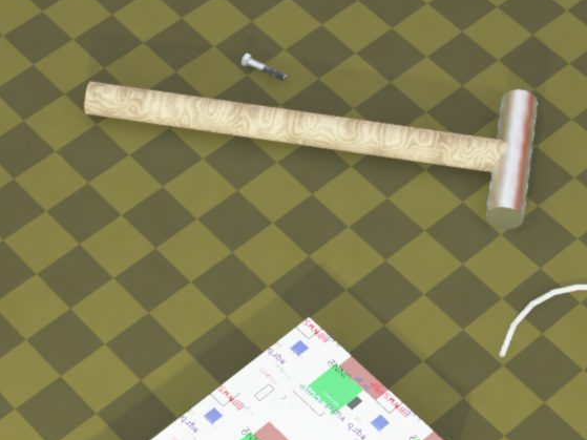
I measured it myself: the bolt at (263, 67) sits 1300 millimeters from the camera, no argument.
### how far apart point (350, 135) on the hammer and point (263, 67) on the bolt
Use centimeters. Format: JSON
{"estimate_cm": 9}

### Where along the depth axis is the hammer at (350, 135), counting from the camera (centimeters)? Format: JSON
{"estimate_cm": 125}

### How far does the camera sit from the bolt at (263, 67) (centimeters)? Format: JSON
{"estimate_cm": 130}

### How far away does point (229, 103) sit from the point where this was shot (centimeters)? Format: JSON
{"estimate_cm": 126}

